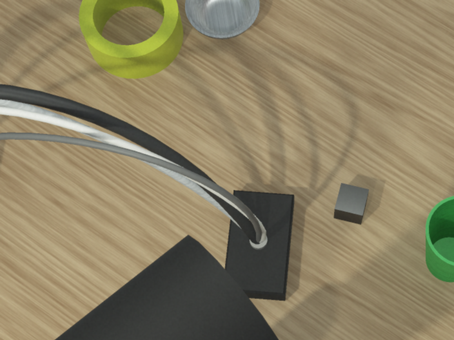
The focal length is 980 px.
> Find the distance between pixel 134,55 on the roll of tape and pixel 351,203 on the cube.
Approx. 27.6 cm
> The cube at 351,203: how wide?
Approx. 3 cm
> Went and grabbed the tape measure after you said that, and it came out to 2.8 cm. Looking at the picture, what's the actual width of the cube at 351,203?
2.8 cm
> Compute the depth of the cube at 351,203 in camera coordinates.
Approx. 92.9 cm
